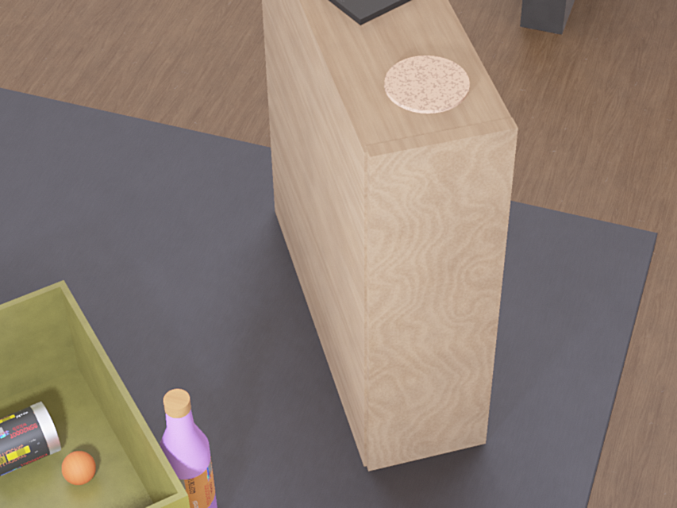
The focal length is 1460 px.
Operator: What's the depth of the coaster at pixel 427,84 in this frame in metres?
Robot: ~1.55 meters
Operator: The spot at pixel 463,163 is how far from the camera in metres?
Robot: ~1.52 meters
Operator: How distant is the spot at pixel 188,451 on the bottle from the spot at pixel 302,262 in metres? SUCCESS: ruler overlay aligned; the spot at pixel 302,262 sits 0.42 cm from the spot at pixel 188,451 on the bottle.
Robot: That 0.42 cm doesn't fit this picture. I'd estimate 0.42 meters.
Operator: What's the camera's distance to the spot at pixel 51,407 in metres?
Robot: ~1.95 meters
